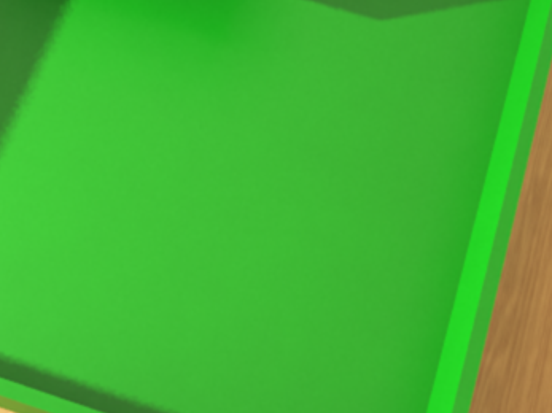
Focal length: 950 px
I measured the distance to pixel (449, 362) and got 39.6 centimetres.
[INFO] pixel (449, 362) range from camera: 39.6 centimetres
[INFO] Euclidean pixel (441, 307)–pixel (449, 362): 4.2 centimetres
